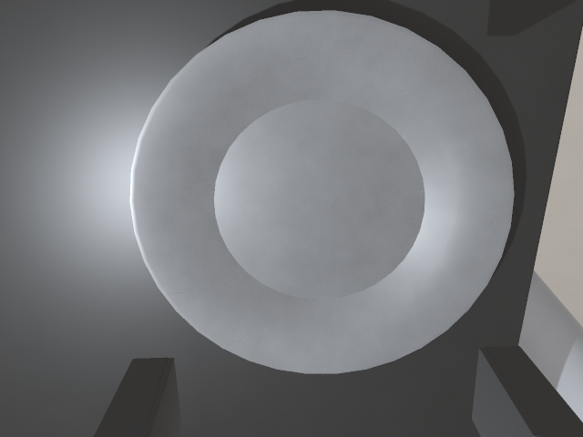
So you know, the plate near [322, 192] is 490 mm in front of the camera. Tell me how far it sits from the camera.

490 mm

